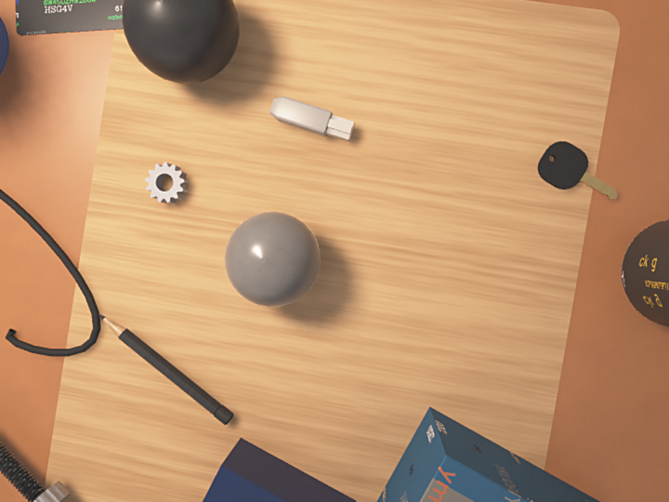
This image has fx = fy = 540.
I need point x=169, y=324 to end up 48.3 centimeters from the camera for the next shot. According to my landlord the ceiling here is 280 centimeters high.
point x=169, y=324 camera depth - 35.7 centimeters.
